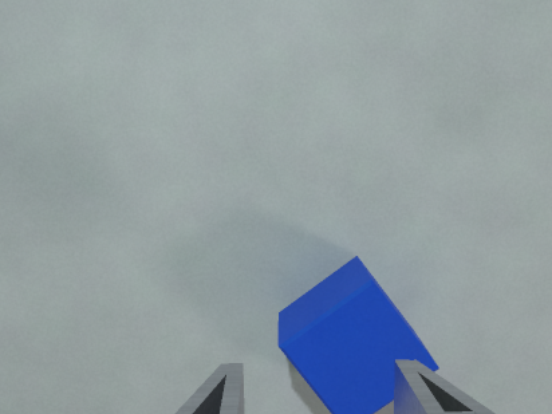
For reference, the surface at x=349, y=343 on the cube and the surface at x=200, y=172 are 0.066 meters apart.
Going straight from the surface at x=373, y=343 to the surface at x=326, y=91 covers 0.072 meters.
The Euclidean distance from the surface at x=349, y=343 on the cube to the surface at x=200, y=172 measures 0.066 meters.
